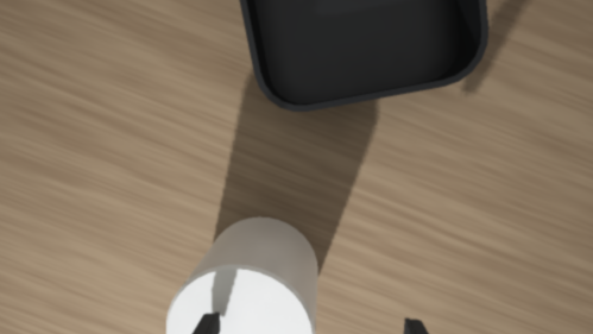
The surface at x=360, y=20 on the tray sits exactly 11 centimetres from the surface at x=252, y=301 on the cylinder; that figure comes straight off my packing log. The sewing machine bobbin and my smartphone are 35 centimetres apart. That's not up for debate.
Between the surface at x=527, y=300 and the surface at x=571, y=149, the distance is 7 centimetres.
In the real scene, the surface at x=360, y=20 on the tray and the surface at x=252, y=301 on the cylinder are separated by 11 centimetres, point to point.
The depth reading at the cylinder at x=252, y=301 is 12 centimetres.
